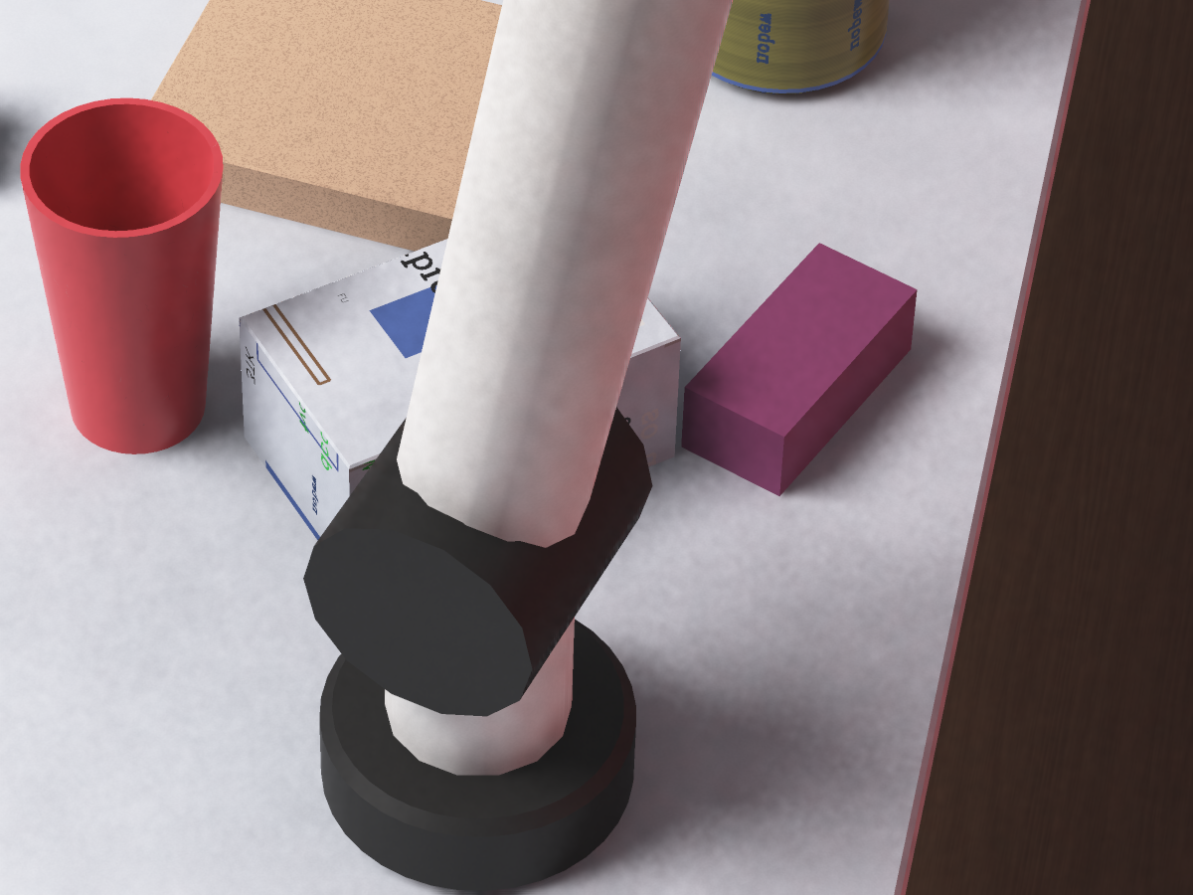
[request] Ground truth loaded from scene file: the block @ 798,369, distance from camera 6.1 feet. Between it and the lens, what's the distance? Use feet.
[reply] That's 6.1 feet.
